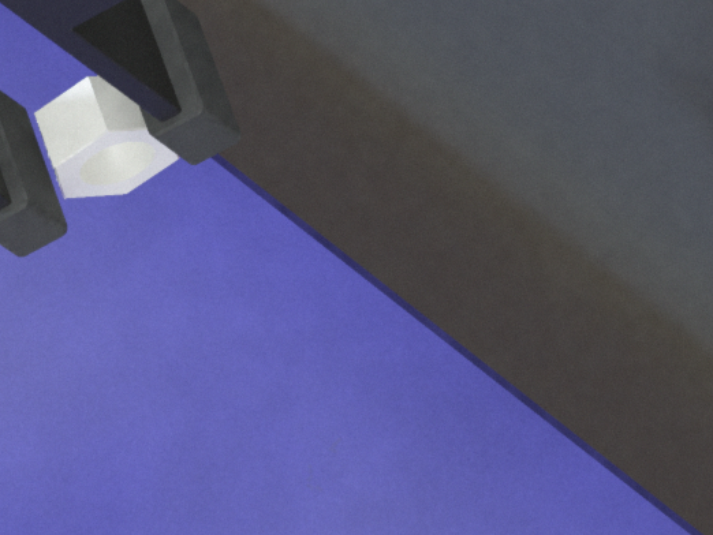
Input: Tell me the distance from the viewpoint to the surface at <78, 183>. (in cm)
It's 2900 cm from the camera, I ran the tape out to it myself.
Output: I think there's been a mix-up: it looks like 97.2 cm, not 2900 cm.
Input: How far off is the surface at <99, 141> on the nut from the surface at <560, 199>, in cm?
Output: Approx. 13.2 cm.
